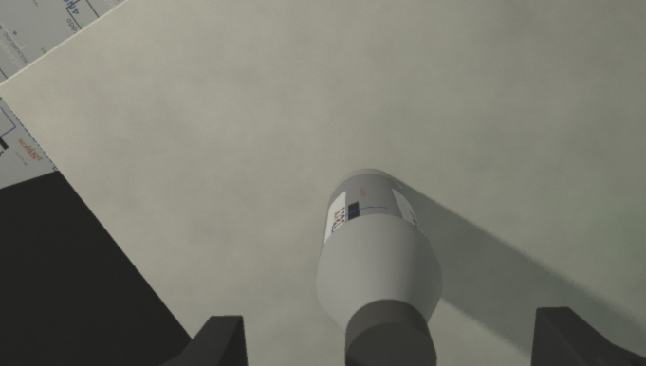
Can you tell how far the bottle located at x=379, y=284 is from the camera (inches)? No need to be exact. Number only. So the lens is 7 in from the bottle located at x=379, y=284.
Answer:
7
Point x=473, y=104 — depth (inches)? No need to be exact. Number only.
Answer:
12
